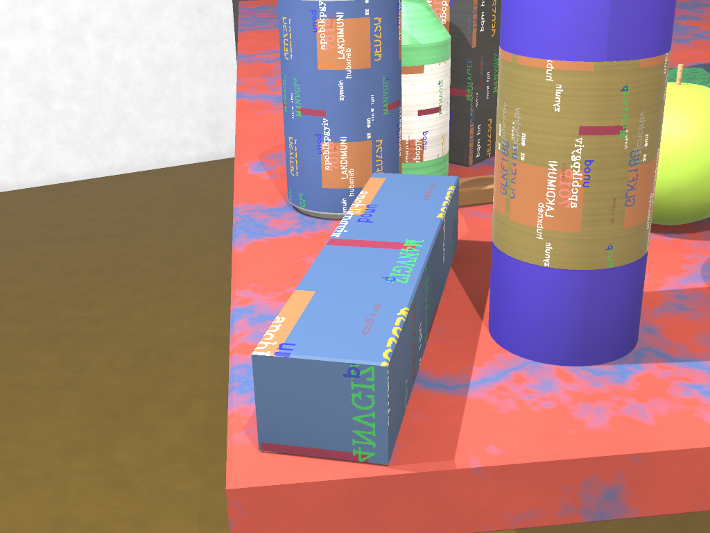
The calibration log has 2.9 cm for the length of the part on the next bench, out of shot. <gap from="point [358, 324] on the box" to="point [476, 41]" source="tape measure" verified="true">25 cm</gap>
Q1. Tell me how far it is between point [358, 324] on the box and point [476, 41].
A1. 25 cm

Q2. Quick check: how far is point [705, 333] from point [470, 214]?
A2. 13.4 cm

